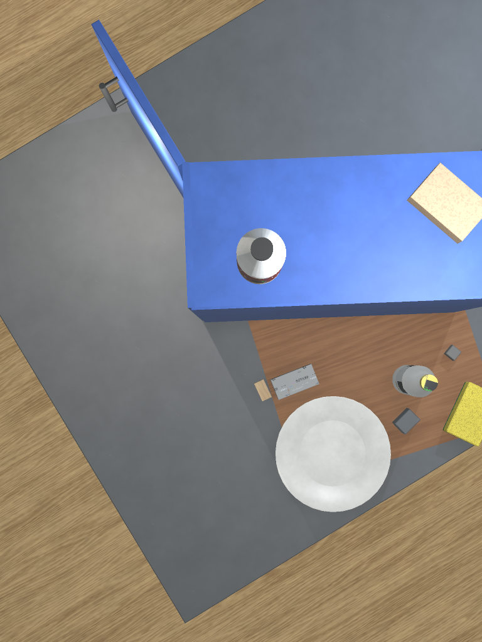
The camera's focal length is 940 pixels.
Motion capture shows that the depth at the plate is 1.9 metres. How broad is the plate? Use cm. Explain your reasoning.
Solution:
Depth ≈ 190.0 cm (given)
Opposite edges: (292, 494), (373, 413)
Span in the image = √((373 − 292)² + (494 − 413)²) = 115 px
Physical span = depth × span in the image / focal length = 190.0 × 115 / 940 = 23.2 cm
